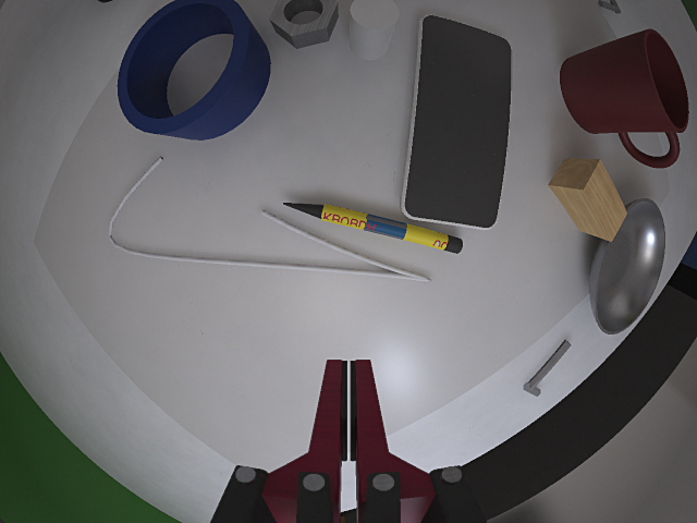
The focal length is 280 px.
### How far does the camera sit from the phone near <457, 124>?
15.8 cm

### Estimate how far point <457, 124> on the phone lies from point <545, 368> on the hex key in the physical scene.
25.1 cm

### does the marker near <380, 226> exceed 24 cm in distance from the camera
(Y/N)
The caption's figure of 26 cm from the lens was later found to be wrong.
N

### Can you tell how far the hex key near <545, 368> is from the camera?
22.5 cm

